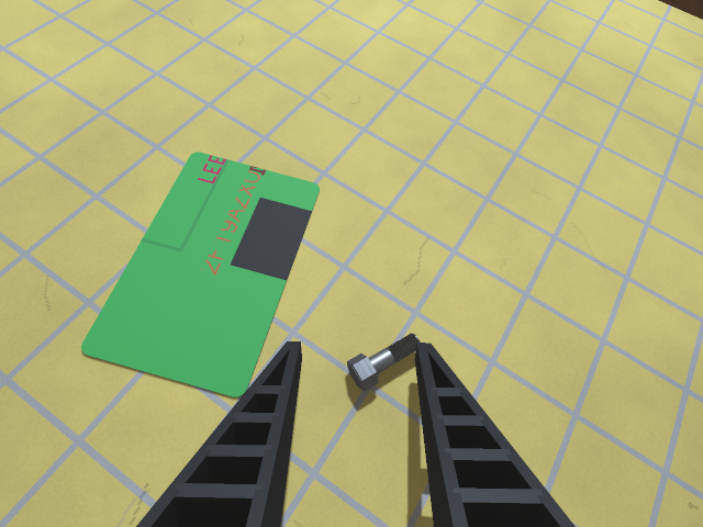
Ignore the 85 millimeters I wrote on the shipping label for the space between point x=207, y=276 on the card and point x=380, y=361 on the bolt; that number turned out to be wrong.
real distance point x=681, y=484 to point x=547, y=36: 215 millimeters
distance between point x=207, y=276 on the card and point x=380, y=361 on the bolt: 67 millimeters
